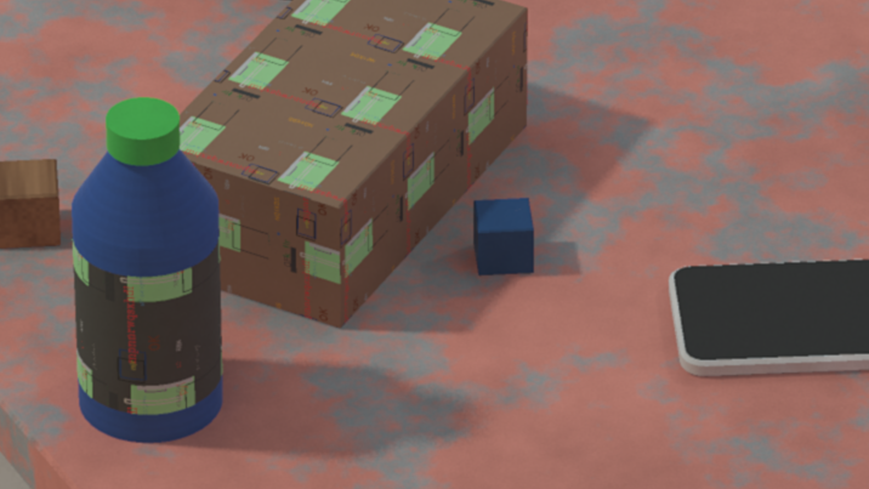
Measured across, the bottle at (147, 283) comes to 0.06 m.
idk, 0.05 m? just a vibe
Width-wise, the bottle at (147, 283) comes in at 0.06 m.
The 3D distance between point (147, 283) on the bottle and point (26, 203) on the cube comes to 0.16 m.
